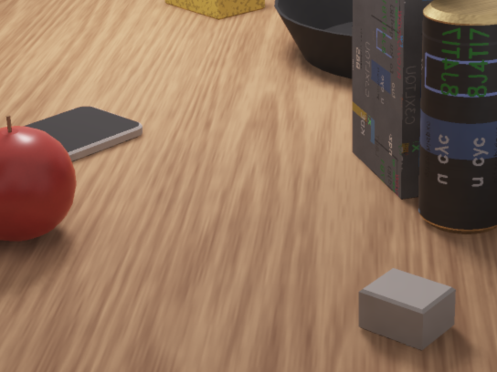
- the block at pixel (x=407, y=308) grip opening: 0.035m
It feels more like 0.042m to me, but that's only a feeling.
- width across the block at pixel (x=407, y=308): 0.035m
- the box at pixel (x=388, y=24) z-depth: 0.722m
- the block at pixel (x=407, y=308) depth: 0.573m
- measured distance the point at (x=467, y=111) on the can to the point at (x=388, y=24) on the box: 0.089m
